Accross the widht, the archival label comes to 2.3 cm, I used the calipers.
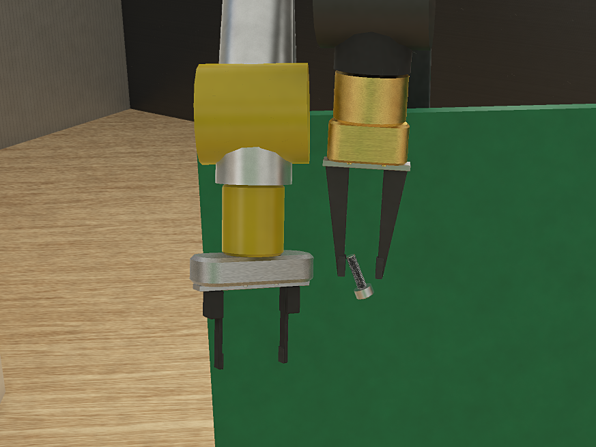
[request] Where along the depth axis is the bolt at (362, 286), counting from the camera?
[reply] The bolt at (362, 286) sits about 106.7 cm away.
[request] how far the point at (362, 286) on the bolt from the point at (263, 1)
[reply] About 31.9 cm, straight-line.
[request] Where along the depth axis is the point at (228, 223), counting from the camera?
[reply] The point at (228, 223) sits about 105 cm away.
